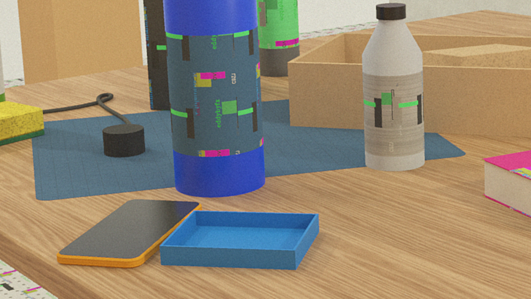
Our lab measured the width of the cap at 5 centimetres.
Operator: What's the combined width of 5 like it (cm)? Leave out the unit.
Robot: 25
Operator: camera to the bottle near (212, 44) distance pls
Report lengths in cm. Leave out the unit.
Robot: 129.4
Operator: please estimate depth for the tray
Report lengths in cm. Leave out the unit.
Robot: 117.9
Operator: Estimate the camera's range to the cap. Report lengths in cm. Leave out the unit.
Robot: 150.3
